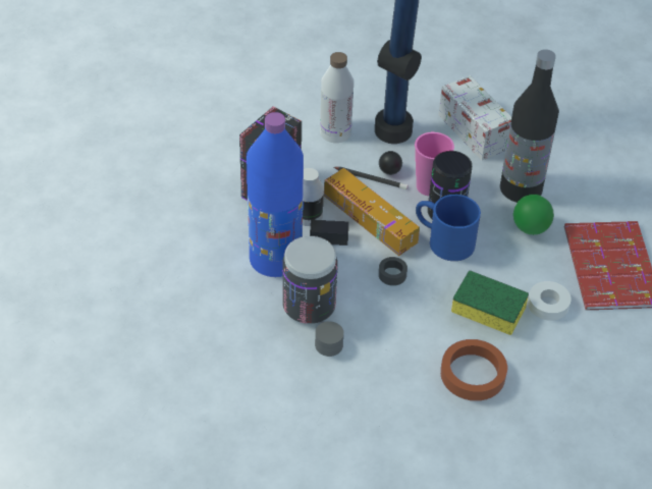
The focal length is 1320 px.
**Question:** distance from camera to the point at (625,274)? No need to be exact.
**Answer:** 220 centimetres

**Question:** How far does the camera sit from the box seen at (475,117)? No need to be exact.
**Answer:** 235 centimetres

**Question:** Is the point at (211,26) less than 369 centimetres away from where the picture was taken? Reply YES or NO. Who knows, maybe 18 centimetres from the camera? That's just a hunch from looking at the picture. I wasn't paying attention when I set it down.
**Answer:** YES

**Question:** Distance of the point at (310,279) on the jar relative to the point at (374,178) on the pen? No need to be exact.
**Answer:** 36 centimetres

